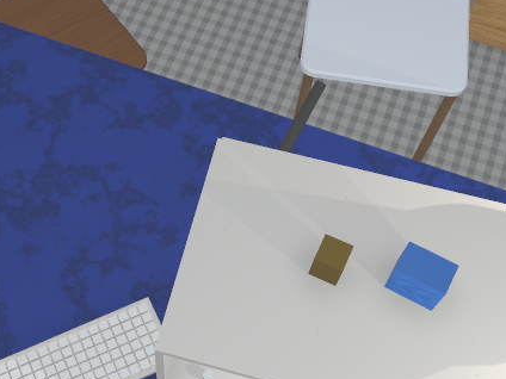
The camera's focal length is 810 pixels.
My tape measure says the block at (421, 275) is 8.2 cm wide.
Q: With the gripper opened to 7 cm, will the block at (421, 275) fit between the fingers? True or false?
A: false
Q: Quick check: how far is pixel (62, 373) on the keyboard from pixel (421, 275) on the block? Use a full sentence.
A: The Euclidean distance from pixel (62, 373) on the keyboard to pixel (421, 275) on the block measures 91.1 cm.
